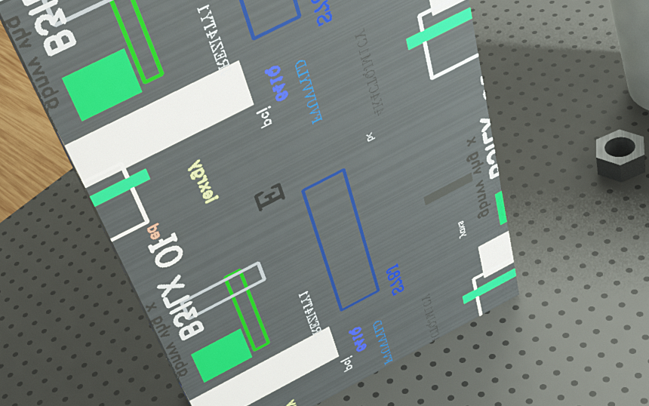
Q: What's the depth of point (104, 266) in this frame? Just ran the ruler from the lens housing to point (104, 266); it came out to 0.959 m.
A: 0.959 m
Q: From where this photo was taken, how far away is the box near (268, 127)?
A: 0.66 m
